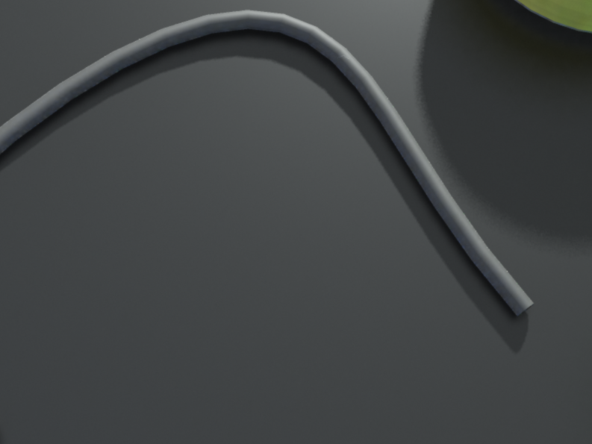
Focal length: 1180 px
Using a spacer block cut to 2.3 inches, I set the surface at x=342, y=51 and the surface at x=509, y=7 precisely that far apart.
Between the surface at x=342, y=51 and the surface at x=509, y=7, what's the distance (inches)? 2.3 inches
